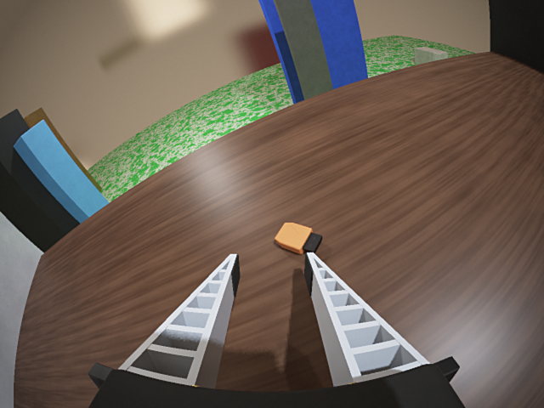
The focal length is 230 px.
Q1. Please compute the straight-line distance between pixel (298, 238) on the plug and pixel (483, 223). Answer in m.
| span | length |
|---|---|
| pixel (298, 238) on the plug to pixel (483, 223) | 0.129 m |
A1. 0.129

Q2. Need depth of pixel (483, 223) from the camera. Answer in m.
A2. 0.106

